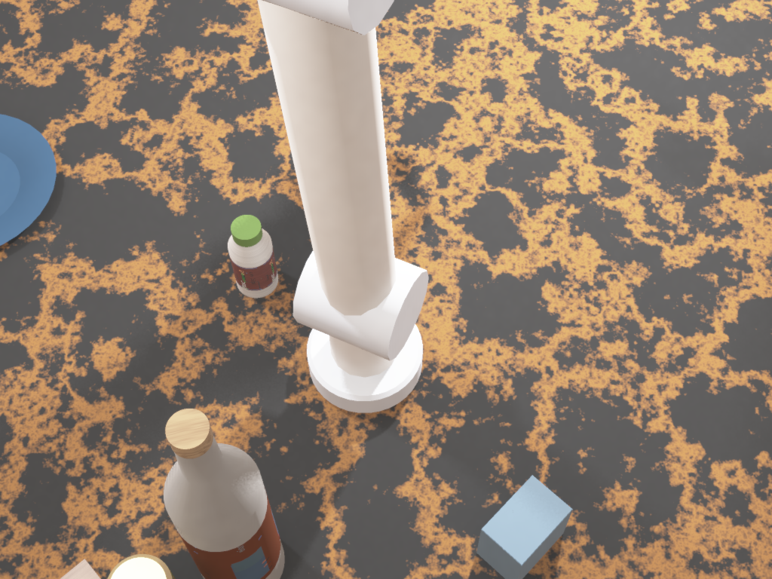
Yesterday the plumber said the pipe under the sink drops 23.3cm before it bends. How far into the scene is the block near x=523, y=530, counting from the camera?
Somewhere near 93cm.
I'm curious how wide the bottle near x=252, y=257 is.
4.4cm, roughly.
